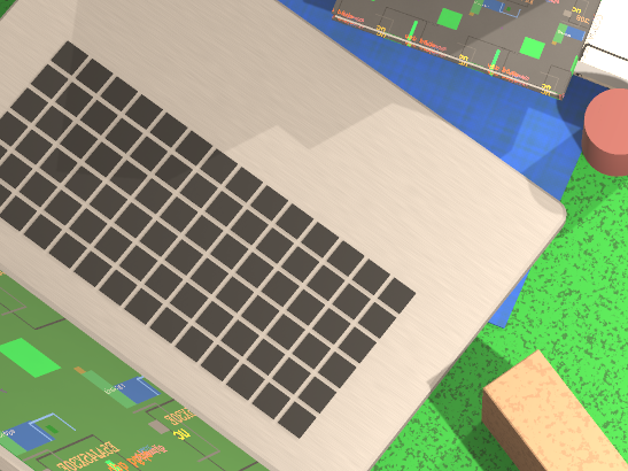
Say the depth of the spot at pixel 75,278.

1.97 metres

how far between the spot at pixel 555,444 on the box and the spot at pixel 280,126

0.27 metres

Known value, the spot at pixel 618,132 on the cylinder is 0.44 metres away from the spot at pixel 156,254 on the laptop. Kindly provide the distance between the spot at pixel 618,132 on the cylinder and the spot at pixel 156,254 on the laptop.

0.44 metres

